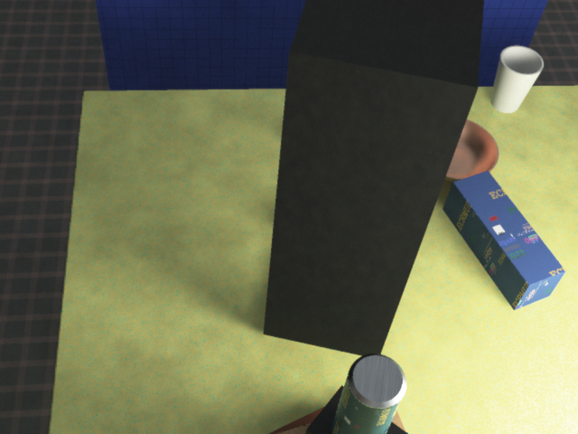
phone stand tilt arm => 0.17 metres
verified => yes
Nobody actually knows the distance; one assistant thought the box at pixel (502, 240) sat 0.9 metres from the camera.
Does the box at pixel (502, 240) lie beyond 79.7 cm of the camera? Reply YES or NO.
YES.
